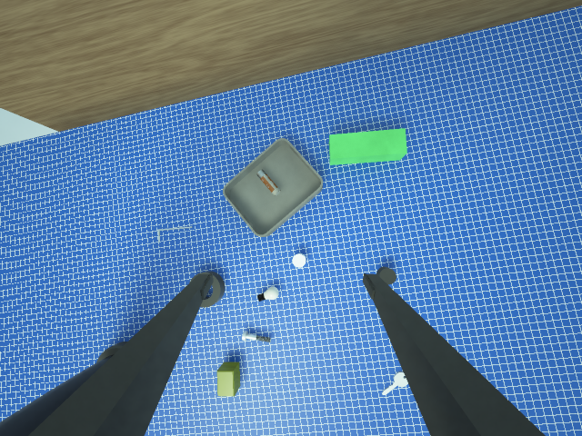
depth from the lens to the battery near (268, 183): 40.9 centimeters.
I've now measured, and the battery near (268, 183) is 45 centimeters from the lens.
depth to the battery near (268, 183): 45 centimeters.
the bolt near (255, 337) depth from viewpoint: 43.5 centimeters.
